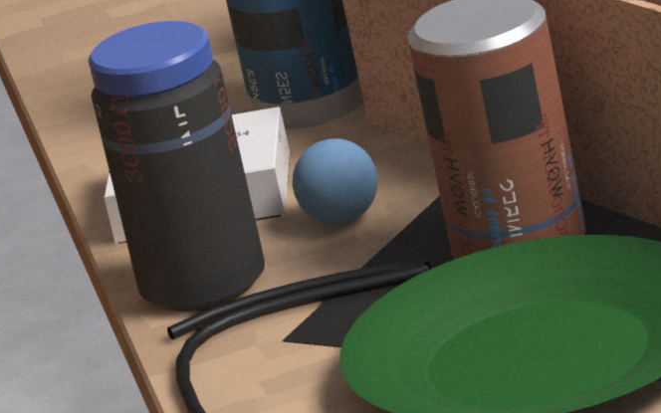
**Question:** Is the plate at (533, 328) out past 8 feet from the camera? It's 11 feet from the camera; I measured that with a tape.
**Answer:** Yes

